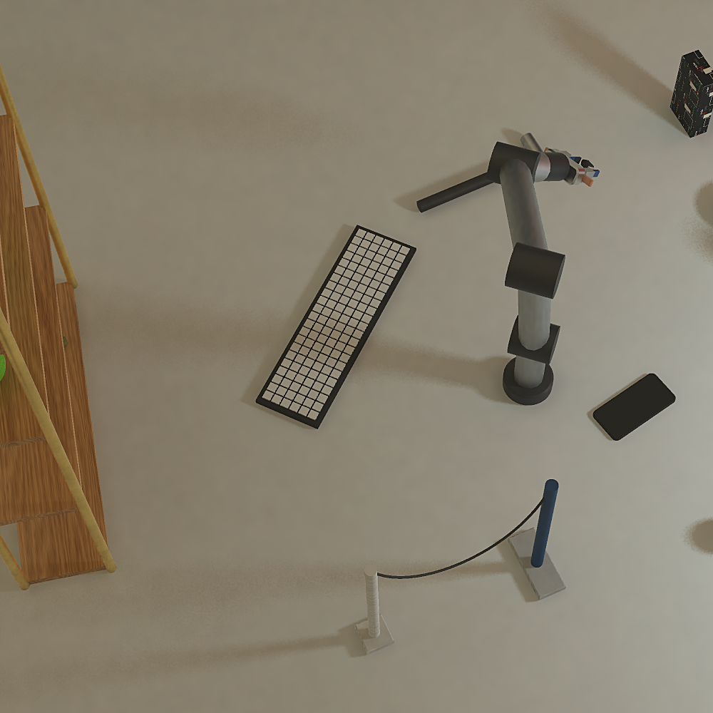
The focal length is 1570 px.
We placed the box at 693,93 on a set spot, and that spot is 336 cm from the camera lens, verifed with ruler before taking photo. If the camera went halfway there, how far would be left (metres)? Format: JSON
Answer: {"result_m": 1.68}
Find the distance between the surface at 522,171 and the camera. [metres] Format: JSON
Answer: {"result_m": 2.88}
